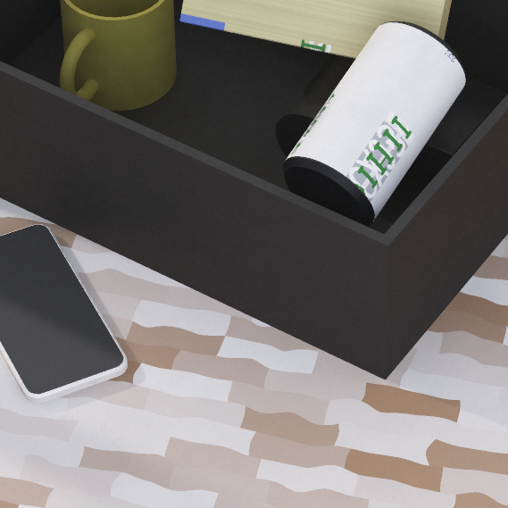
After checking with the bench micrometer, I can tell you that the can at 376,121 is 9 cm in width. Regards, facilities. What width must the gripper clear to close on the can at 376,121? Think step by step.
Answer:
Real size = 9.0 cm (given)
No estimate is needed, so the answer is 9.0 cm.
